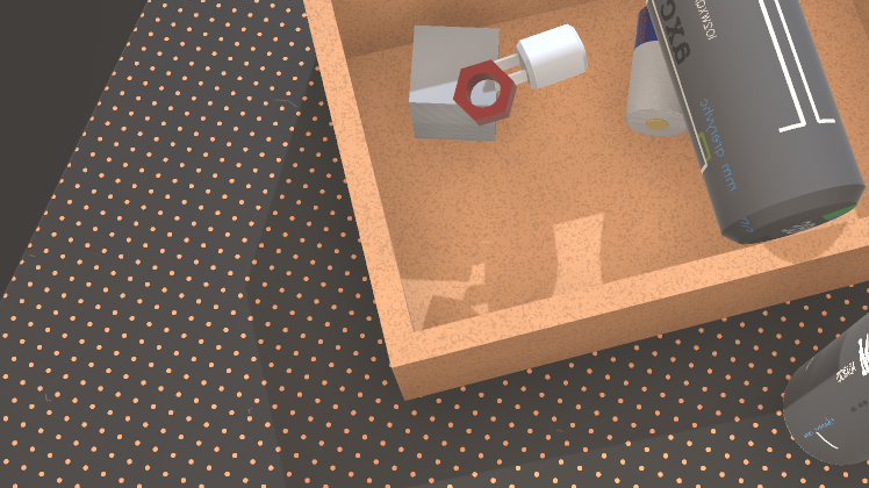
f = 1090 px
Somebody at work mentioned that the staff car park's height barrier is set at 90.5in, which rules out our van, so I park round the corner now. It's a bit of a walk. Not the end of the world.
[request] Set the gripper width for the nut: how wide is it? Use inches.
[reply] 1.2in
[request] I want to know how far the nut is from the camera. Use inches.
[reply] 20.3in
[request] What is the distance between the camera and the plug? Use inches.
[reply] 20.4in
